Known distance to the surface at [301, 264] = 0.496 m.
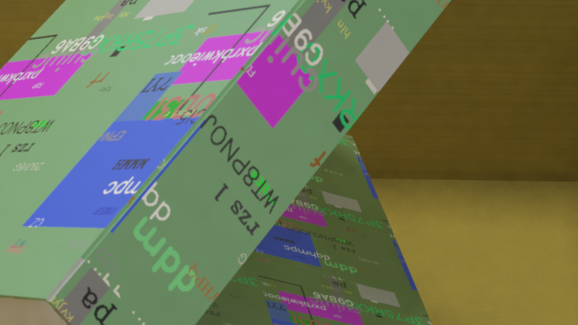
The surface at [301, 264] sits 0.496 m from the camera.
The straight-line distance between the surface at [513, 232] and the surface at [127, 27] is 0.214 m.
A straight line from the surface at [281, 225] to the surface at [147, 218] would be 0.134 m long.
